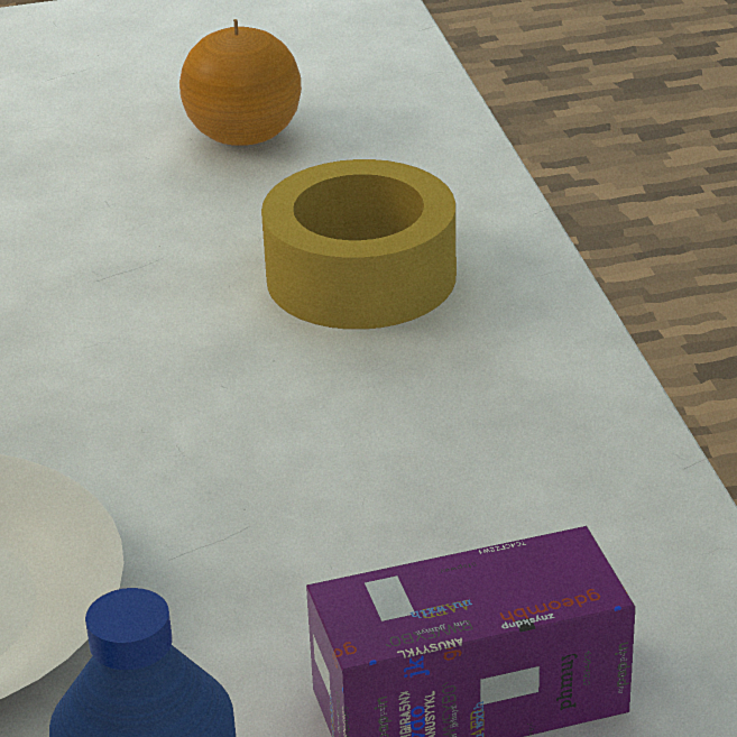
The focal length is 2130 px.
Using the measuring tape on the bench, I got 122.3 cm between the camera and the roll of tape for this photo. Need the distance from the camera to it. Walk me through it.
Depth = 122.3 cm, as given
So the depth is 122.3 cm.
